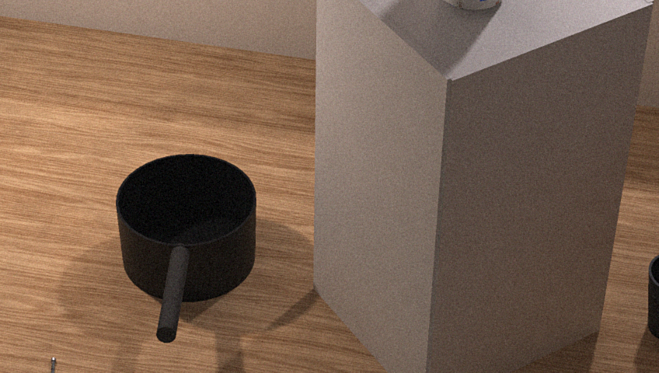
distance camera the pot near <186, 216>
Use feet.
7.3 ft
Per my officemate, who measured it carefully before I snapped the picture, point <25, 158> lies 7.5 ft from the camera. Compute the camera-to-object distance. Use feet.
7.5 ft
